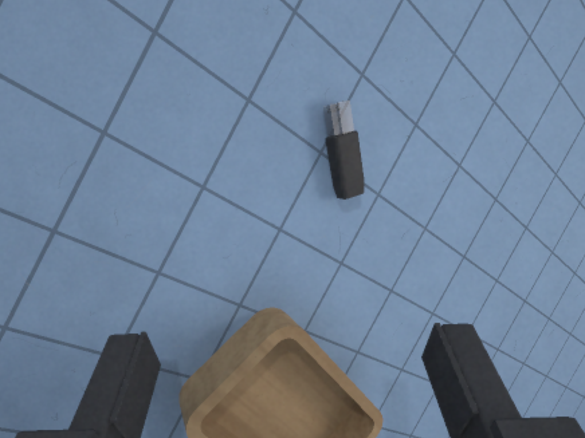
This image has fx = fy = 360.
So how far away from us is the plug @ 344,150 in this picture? Depth: 183 millimetres.
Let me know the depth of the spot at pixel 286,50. 174 millimetres from the camera.
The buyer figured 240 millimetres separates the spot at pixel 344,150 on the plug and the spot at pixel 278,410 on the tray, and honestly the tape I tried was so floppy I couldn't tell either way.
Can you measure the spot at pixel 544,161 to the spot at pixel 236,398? Approximately 268 millimetres.
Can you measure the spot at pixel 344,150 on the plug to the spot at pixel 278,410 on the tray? It's about 153 millimetres.
